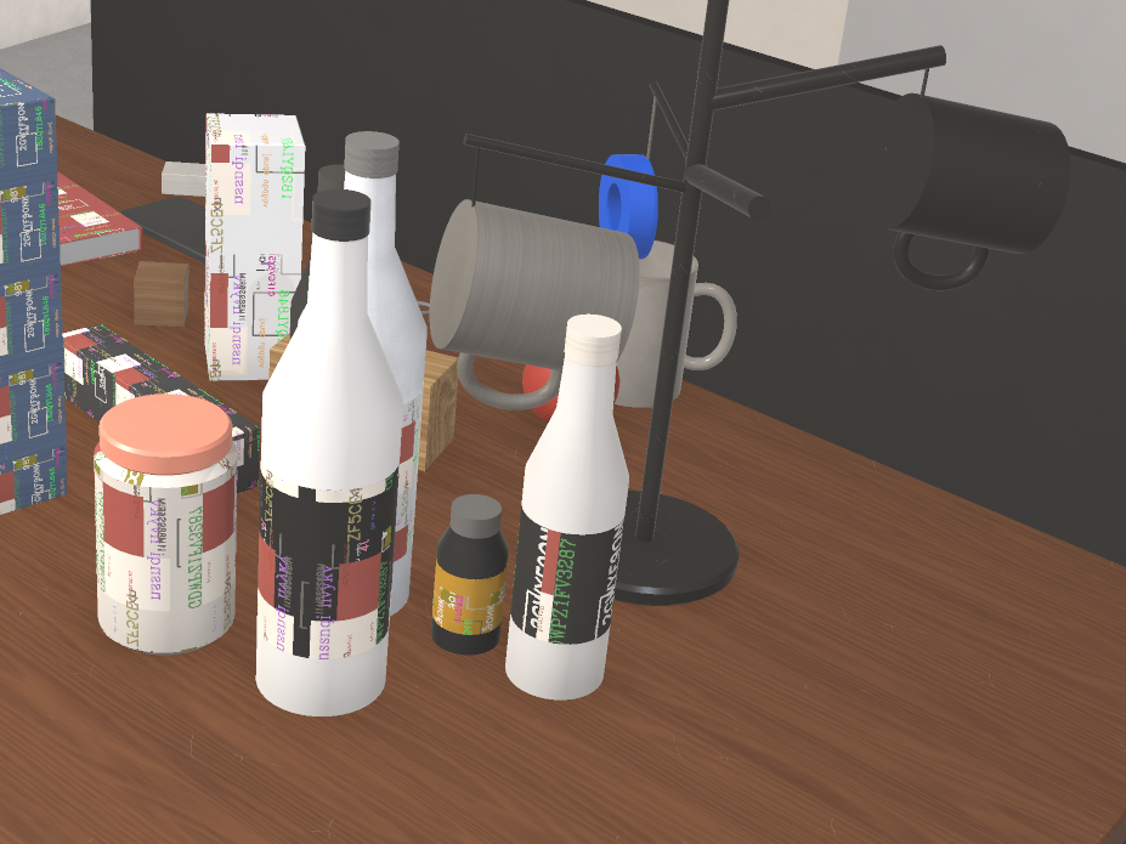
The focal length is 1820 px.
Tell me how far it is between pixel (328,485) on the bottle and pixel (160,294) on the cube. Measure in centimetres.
54.2 cm.

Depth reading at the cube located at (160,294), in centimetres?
145.4 cm.

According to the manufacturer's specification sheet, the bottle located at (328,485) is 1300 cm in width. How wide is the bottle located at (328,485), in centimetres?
That 1300 cm doesn't fit this picture. I'd estimate 7.3 cm.

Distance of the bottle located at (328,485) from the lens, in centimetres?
96.9 cm.

